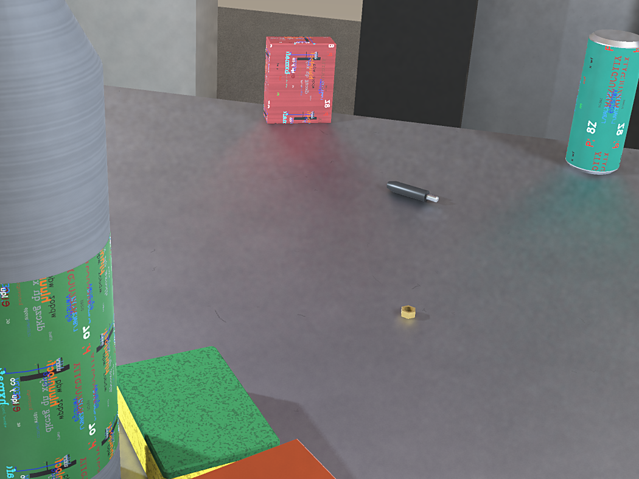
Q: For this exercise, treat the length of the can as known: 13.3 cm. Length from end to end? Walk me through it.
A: Physical size ≈ 13.3 cm (your figure)
So the length is 13.3 cm.
